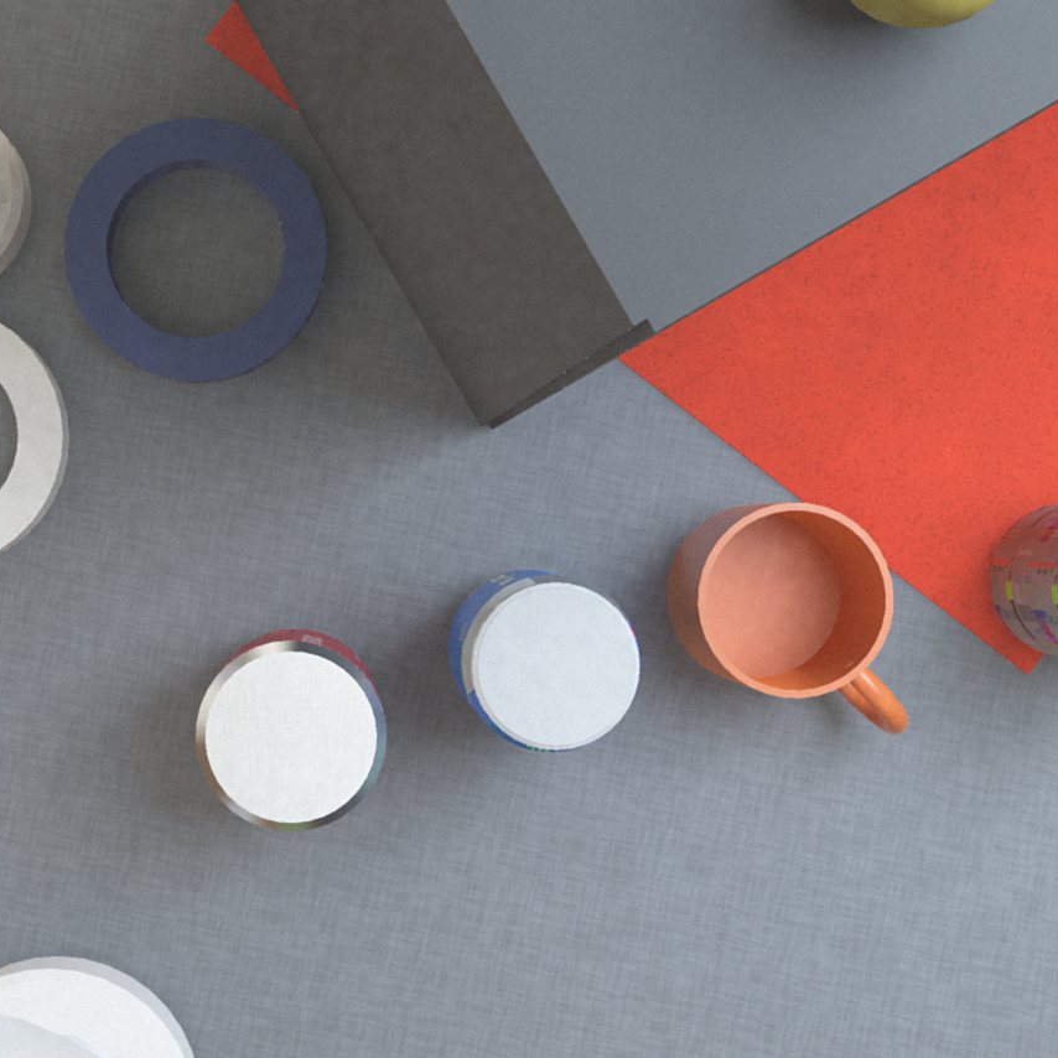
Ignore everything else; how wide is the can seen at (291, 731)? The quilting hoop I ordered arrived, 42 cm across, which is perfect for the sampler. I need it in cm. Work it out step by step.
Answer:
Depth ~ 84.7 cm
Edges: (198, 758), (381, 703)
Size in the image = sqrt((381 - 198)**2 + (758 - 703)**2) = 191 px
Focal length ~ 2200 px
Real size = depth * size in the image / focal length = 84.7 * 191 / 2200 = 7.4 cm
